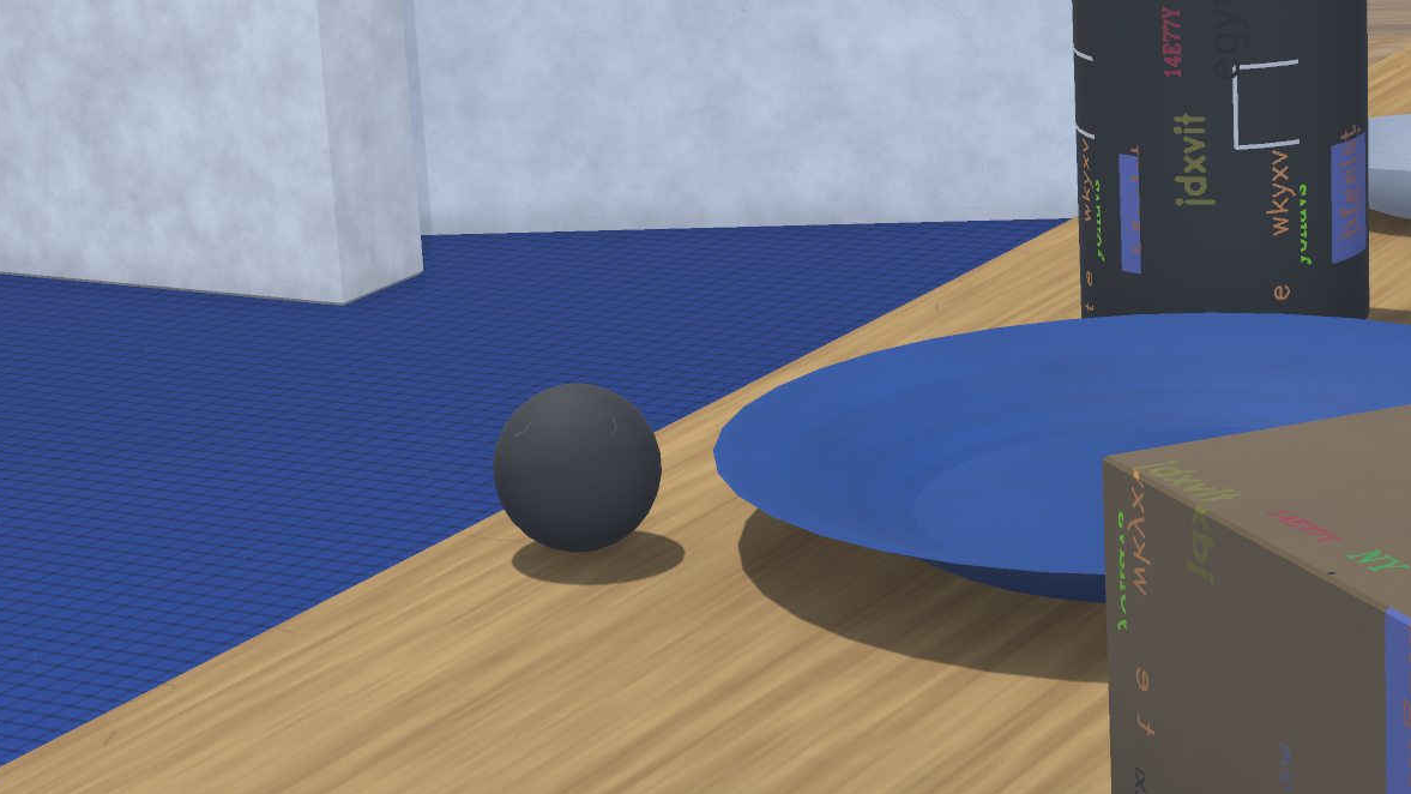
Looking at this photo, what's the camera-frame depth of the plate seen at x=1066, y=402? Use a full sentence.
The plate seen at x=1066, y=402 sits 37.6in from the camera.

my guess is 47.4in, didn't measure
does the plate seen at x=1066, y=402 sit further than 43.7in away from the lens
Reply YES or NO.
NO

